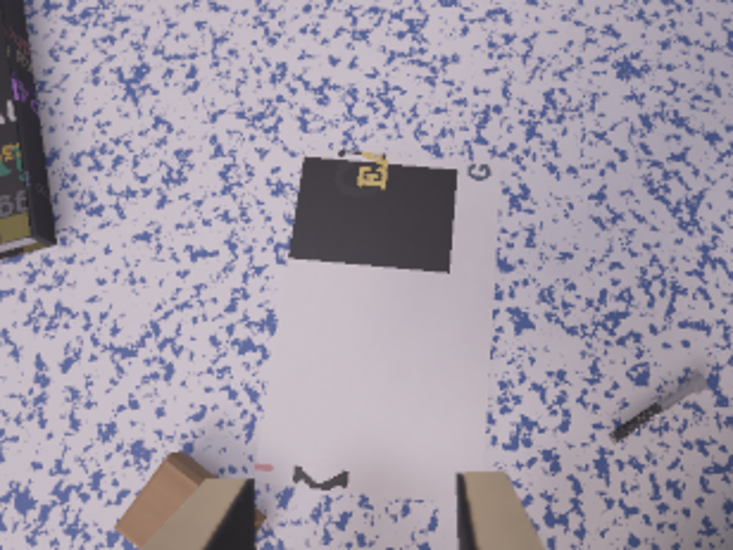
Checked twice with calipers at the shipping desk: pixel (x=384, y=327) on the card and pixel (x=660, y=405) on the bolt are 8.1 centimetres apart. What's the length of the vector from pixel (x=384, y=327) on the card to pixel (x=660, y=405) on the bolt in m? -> 0.081 metres.
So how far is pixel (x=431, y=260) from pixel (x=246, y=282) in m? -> Roughly 0.057 metres.
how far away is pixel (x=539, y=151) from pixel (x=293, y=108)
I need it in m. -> Roughly 0.082 metres.
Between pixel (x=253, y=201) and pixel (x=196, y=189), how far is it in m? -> Roughly 0.019 metres.
